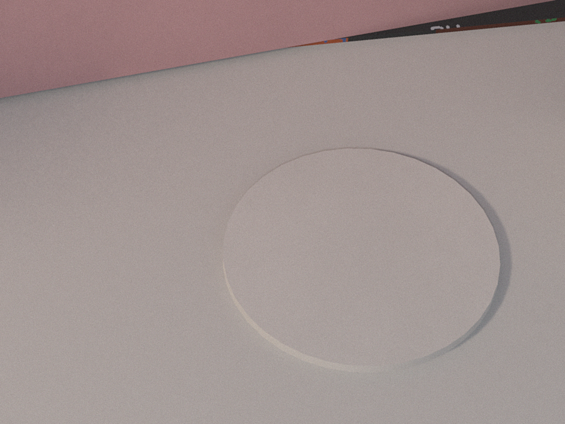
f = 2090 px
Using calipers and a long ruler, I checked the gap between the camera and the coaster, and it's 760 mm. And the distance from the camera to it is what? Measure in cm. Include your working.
Depth = 76.0 cm, as given
No estimate is needed, so the answer is 76.0 cm.
